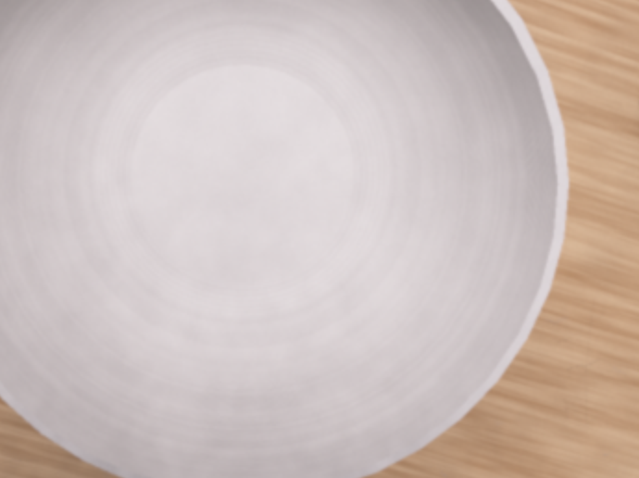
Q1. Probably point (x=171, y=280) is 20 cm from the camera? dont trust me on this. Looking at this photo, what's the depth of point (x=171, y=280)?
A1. about 30.1 cm

